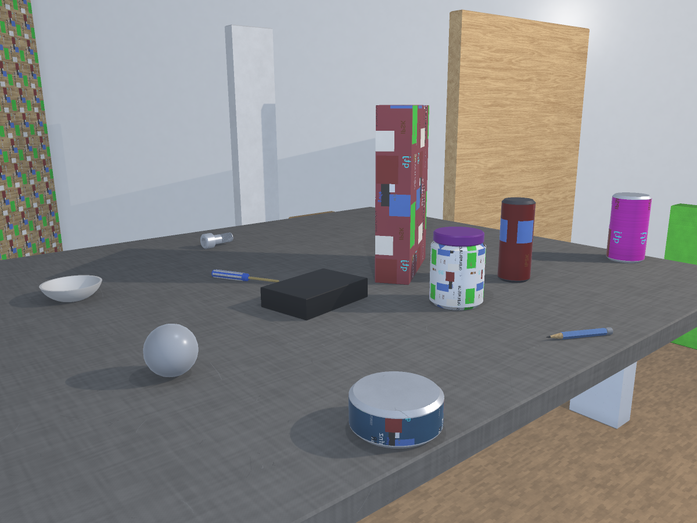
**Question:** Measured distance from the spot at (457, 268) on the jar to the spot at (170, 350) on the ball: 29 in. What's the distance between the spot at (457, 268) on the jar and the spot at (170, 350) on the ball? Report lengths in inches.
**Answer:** 29 in

